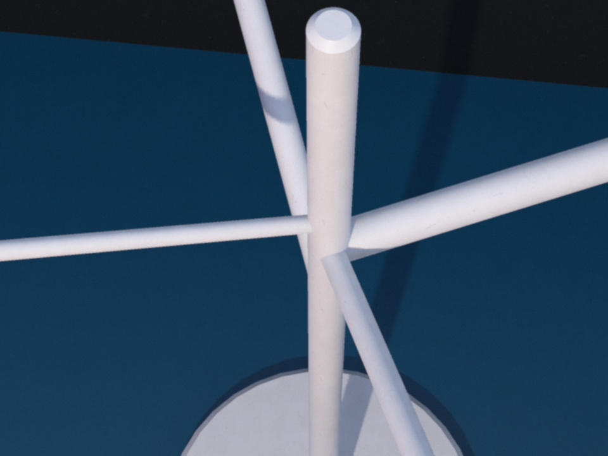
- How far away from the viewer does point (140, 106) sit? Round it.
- 80 cm
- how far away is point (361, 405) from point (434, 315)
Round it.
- 7 cm
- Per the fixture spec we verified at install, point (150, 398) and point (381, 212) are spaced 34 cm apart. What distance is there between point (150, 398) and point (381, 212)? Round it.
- 34 cm
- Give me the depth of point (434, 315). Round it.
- 75 cm
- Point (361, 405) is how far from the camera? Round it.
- 72 cm
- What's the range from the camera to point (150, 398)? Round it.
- 74 cm
